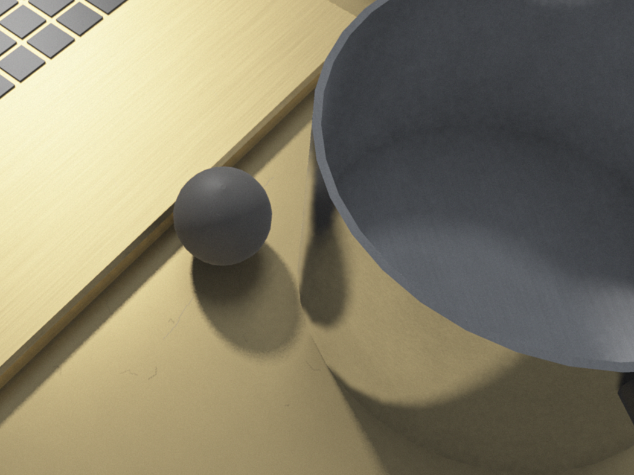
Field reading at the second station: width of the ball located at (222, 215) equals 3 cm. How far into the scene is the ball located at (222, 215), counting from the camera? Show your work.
True span = 3.0 cm, as given
Edges: (173, 216), (272, 216)
Apparent span = 272 - 173 = 99 px
Focal length: about 920 px
Depth = focal length * true span / apparent span = 920 * 3.0 / 99 = 27.9 cm
